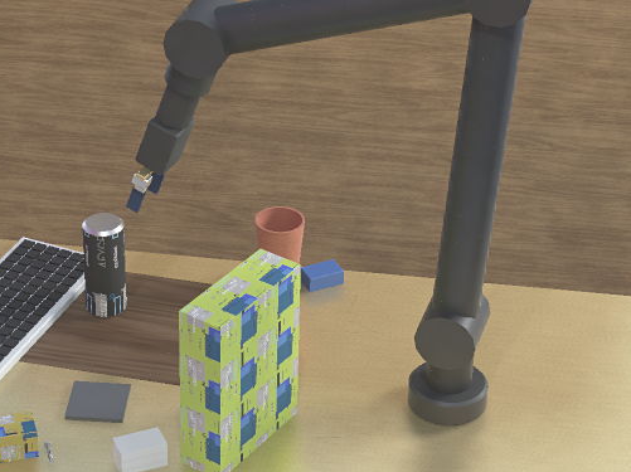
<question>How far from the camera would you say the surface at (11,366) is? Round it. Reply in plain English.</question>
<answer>Roughly 2.6 m from the viewpoint.</answer>
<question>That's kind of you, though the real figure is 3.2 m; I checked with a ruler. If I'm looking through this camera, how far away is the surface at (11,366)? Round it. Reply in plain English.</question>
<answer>It's 3.2 m, as stated.</answer>
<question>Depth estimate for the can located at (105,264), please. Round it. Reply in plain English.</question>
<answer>The camera is 3.3 m from the can located at (105,264).</answer>
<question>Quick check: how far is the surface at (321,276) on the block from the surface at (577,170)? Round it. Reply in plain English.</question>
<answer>I get 0.6 m.</answer>
